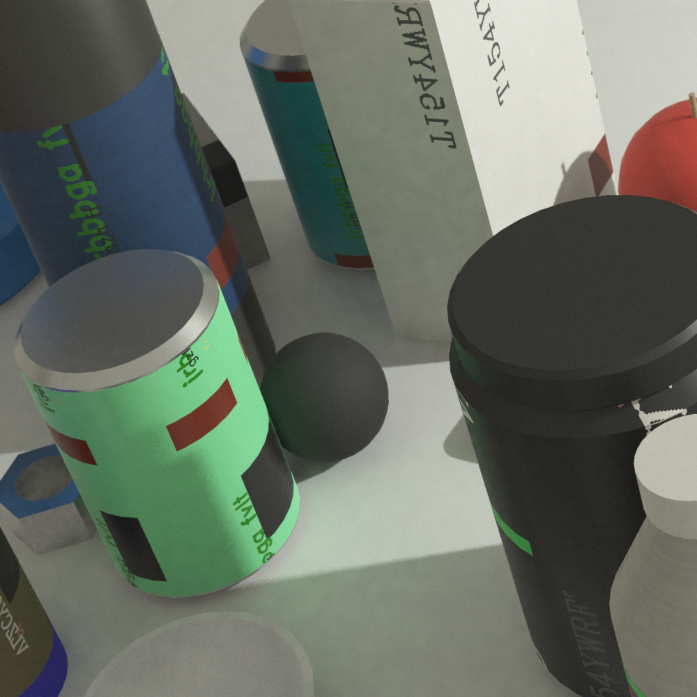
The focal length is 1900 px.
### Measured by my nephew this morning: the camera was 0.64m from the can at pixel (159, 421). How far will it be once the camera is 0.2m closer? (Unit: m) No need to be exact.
That would be 0.44m.

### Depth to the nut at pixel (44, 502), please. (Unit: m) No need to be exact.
The range from the camera to the nut at pixel (44, 502) is 0.73m.

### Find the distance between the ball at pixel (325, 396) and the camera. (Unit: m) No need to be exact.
The camera is separated from the ball at pixel (325, 396) by 0.7m.

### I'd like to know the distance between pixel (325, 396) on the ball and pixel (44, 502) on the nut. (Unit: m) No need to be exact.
The straight-line distance between pixel (325, 396) on the ball and pixel (44, 502) on the nut is 0.12m.

